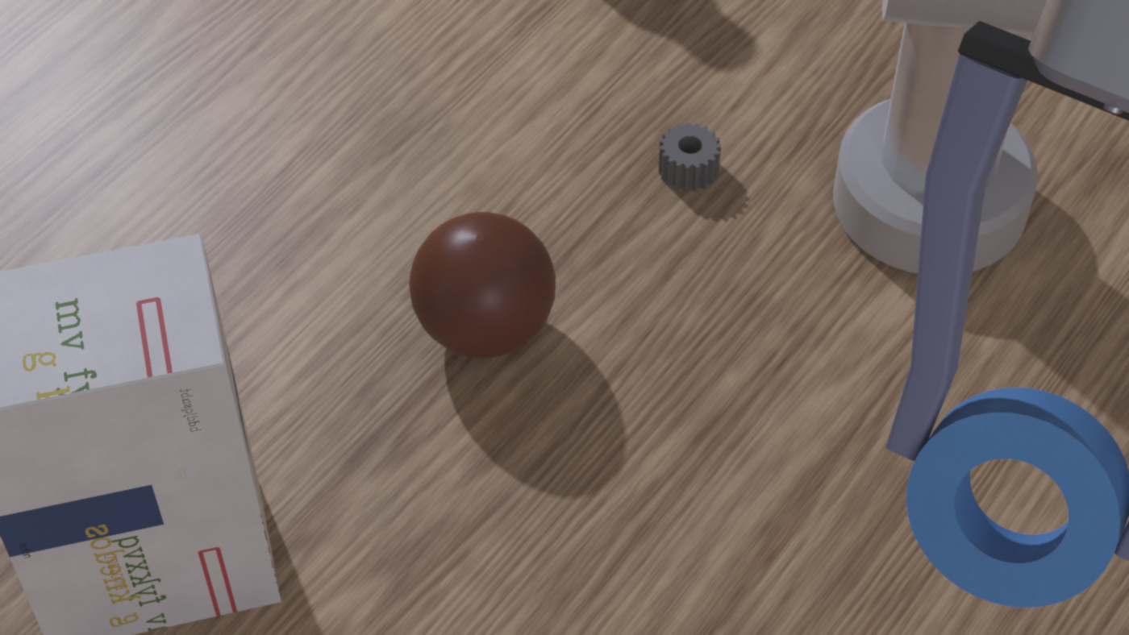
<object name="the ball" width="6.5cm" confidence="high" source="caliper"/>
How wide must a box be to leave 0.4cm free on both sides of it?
It works out to 7.3cm.

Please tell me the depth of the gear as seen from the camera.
The camera is 95.8cm from the gear.

